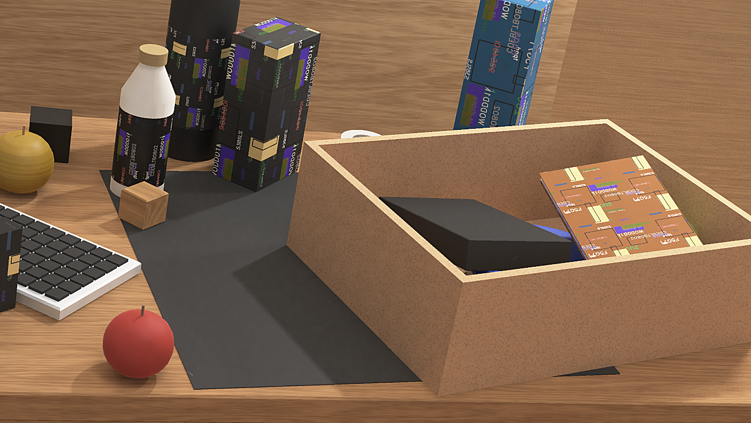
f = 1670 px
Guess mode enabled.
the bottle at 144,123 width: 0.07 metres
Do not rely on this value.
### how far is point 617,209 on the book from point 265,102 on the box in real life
I get 0.4 metres.

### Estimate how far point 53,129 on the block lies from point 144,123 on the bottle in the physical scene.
approx 0.13 metres

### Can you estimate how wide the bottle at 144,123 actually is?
Roughly 0.06 metres.

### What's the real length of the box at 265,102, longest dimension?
About 0.19 metres, I think.

